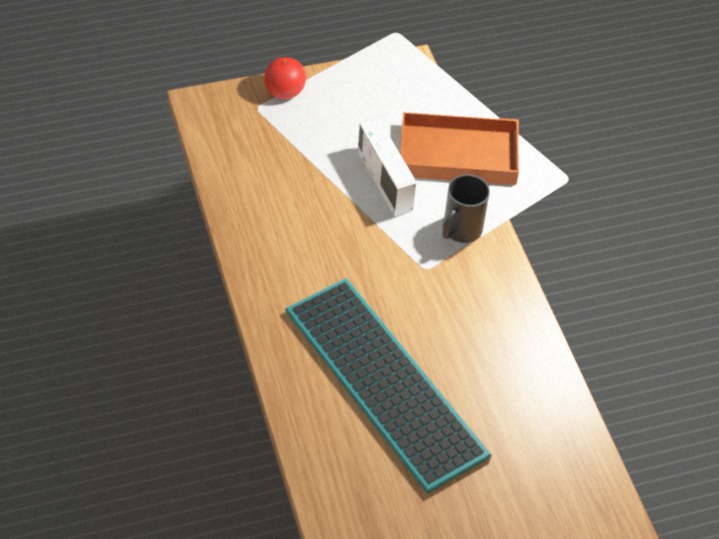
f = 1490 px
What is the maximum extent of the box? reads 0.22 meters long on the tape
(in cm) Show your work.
Real size: about 22.0 cm (your figure)
No estimate is needed, so the answer is 22.0 cm.
